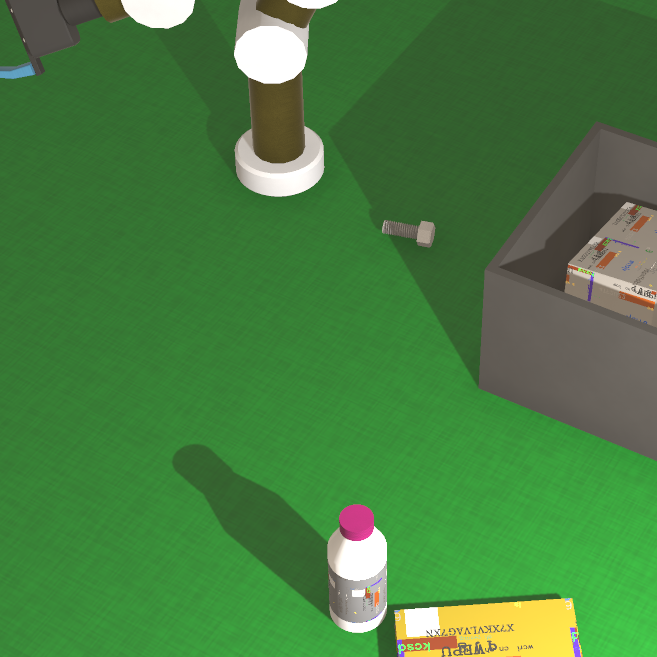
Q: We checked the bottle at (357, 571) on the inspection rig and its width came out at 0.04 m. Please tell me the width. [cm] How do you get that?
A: True span ≈ 4.0 cm (given)
No estimate is needed, so the answer is 4.0 cm.
